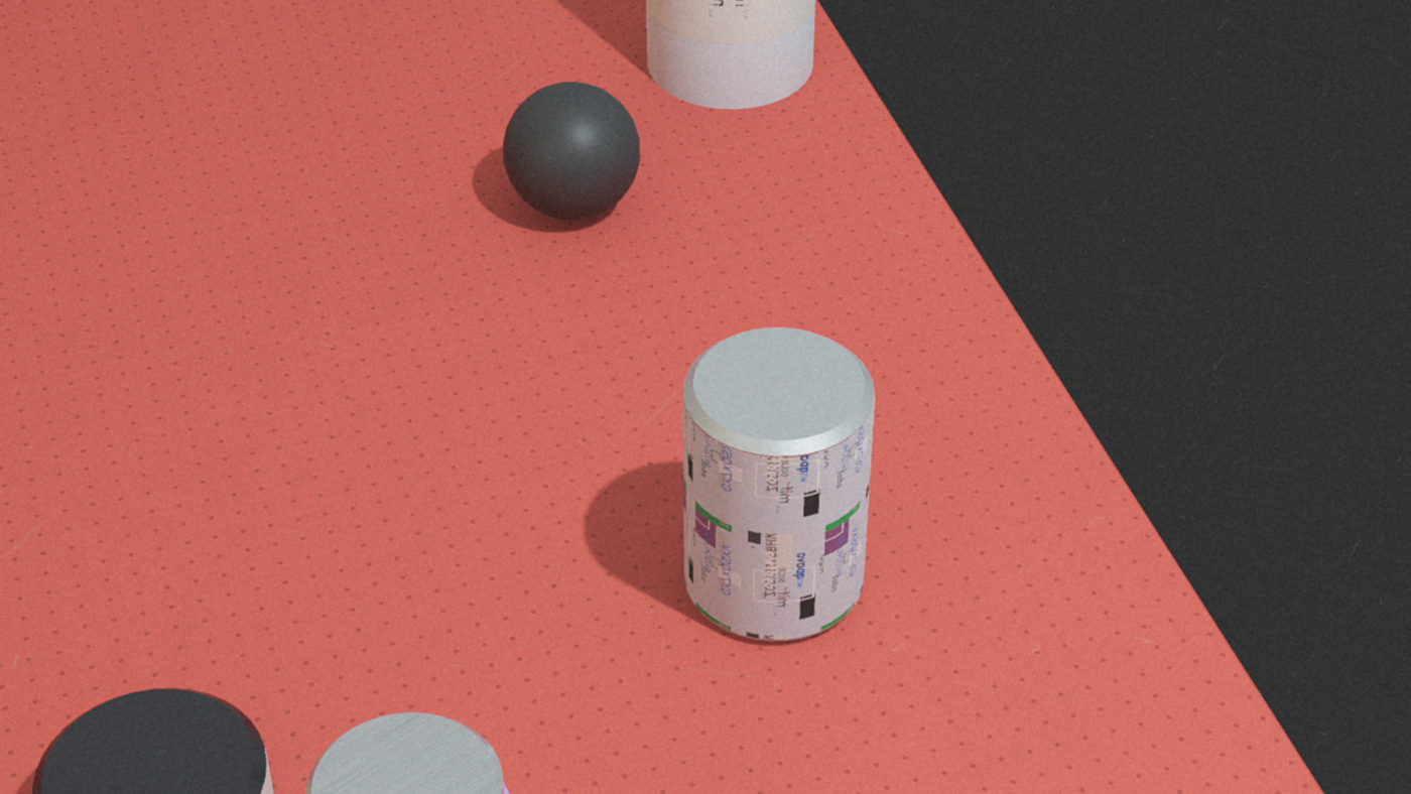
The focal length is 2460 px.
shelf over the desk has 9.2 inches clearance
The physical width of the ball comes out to 2.5 inches.
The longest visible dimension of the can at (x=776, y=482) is 5 inches.
